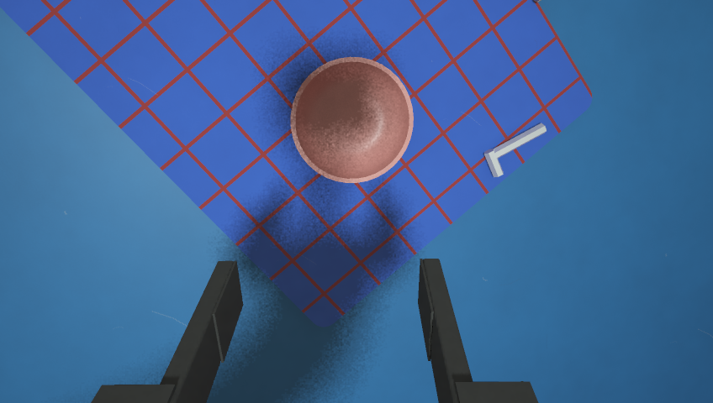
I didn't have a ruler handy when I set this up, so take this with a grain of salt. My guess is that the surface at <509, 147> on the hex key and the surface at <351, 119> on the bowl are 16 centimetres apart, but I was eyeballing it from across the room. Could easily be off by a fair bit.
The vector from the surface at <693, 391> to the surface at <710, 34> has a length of 32.7 centimetres.
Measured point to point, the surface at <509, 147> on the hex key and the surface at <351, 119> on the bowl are 12 centimetres apart.
